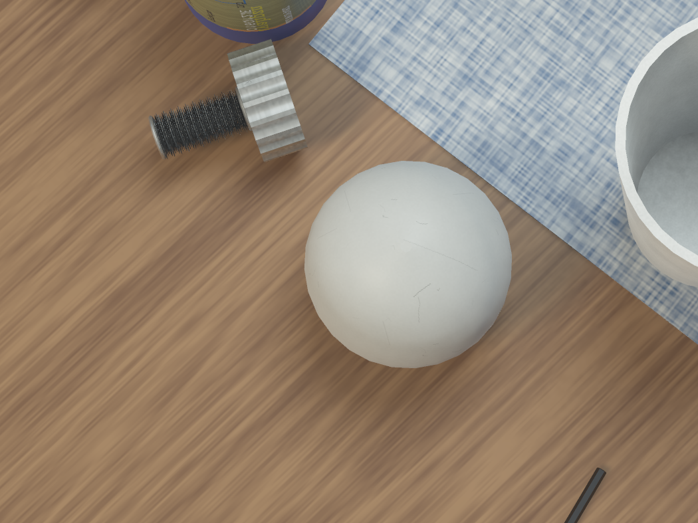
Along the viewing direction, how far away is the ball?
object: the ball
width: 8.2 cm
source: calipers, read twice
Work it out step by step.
Real size ≈ 8.2 cm (from the question)
Endpoints: (305, 259), (510, 269)
Size in pixels = √((510 − 305)² + (269 − 259)²) = 205 px
Focal length ≈ 1890 px
Distance = focal length × real size ÷ size in pixels = 1890 × 8.2 ÷ 205 = 75.6 cm
